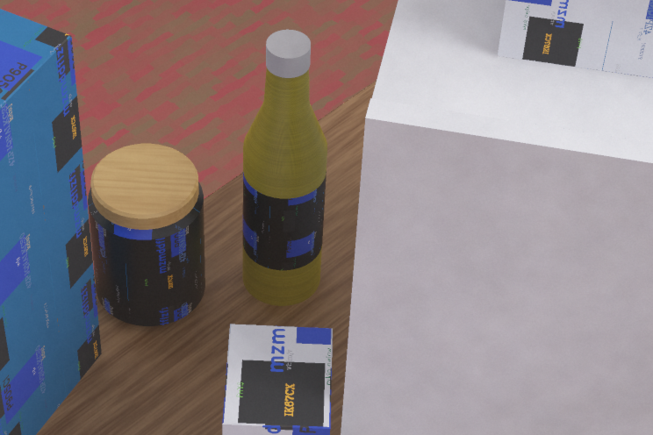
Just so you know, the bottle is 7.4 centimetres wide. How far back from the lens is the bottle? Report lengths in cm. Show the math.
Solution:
Actual size ≈ 7.4 cm (from the question)
Opposite edges: (243, 167), (326, 167)
Apparent size = 326 − 243 = 83 px
Focal length ≈ 1660 px
Distance from the camera = focal length × actual size / apparent size = 1660 × 7.4 / 83 = 148.0 cm
